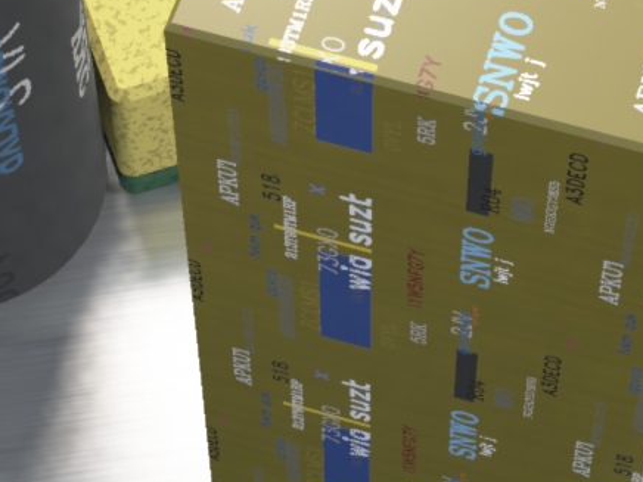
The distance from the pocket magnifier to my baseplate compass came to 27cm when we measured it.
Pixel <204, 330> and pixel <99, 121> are 16cm apart.
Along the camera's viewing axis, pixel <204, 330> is 40cm out.
